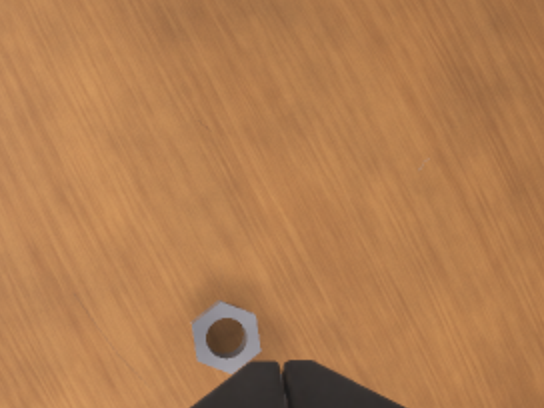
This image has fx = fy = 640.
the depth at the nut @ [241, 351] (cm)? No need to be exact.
25 centimetres or so.
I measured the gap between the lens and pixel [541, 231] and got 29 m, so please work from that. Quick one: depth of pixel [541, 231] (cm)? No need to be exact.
About 29 centimetres, going by the photo. Is 29 m a typo?
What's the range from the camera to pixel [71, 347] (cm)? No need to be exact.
Looks like 25 centimetres.
